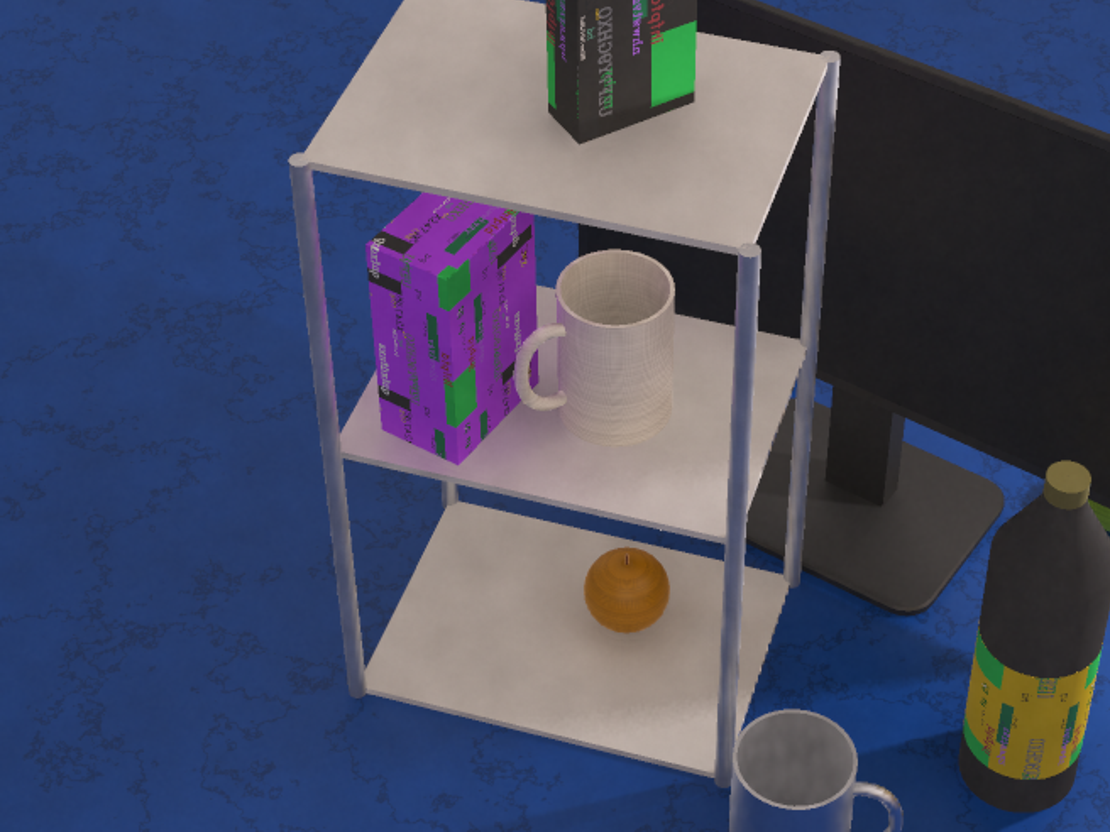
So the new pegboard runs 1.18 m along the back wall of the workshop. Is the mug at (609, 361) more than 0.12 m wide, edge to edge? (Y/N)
N

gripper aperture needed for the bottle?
It's about 0.09 m across.

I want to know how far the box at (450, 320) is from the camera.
About 1.61 m.

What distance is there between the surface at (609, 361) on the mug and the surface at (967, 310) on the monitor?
About 0.31 m.

